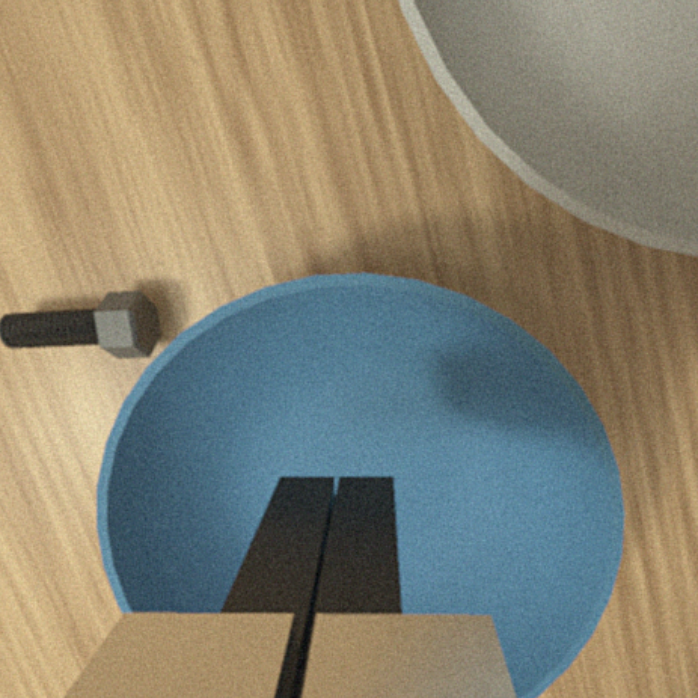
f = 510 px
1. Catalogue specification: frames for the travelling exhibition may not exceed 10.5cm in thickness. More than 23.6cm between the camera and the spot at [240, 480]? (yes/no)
no
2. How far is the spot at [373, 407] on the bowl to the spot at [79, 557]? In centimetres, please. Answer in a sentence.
They're about 12.7cm apart.
